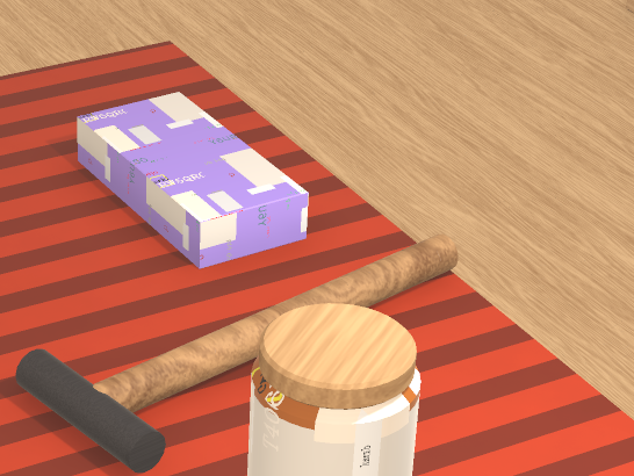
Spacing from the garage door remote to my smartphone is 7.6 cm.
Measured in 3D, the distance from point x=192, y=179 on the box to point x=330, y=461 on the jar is 43.2 cm.
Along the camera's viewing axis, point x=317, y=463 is 104.2 cm out.
